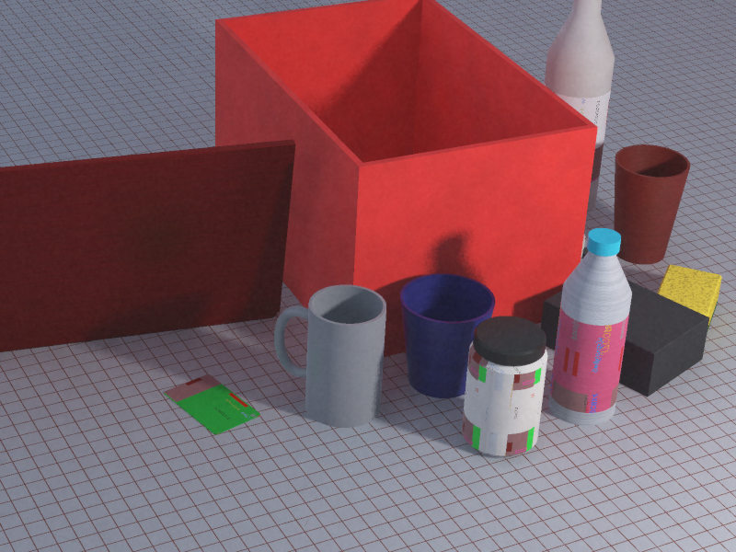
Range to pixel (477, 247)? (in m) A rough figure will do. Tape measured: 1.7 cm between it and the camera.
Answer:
I think there's been a mix-up: it looks like 1.7 metres, not 1.7 cm.
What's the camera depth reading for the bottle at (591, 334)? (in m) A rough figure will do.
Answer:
around 1.6 metres
